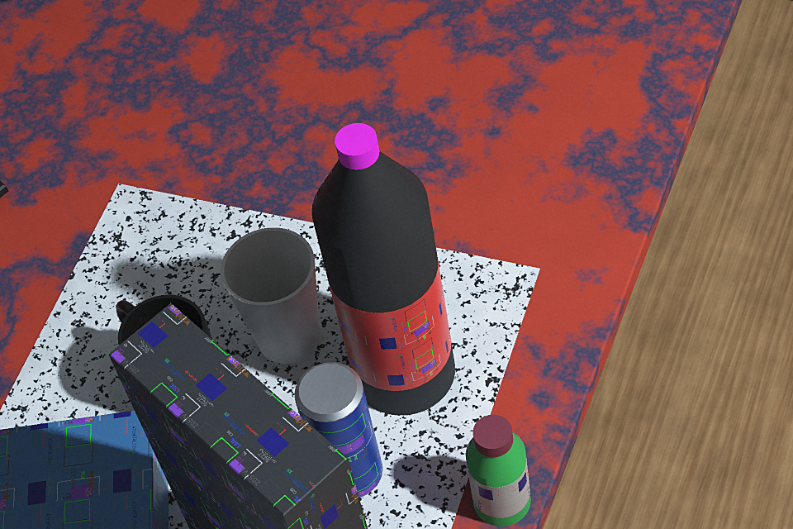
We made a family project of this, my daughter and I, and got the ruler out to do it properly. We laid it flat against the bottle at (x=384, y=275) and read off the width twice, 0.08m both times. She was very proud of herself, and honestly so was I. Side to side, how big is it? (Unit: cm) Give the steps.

Real span = 8.0 cm, as given
So the width is 8.0 cm.
